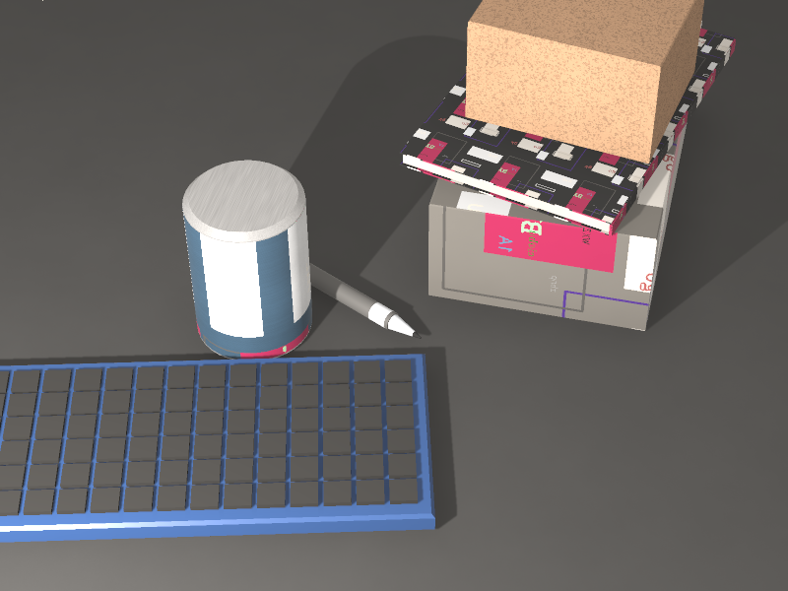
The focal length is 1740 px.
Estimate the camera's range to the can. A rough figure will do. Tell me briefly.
About 103 cm.
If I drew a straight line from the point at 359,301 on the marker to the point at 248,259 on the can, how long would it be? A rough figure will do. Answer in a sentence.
It's about 11 cm.
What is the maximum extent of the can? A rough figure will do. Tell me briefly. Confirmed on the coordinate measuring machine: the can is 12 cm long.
12 cm.
